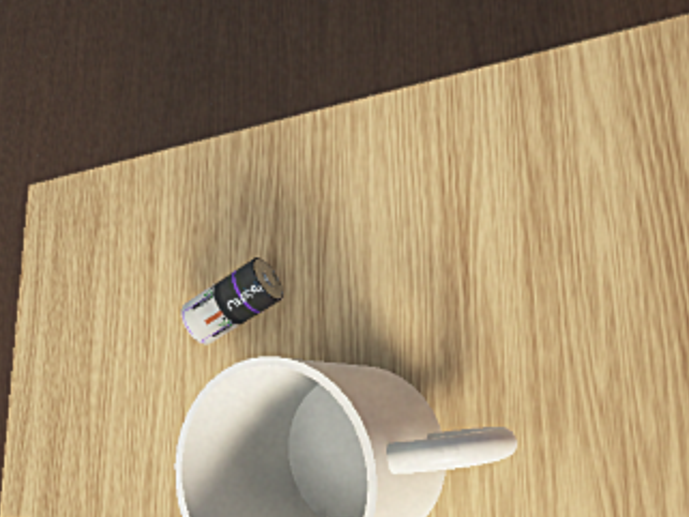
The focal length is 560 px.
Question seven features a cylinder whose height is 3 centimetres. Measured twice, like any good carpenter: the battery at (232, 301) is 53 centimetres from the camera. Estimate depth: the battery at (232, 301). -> 53 centimetres.
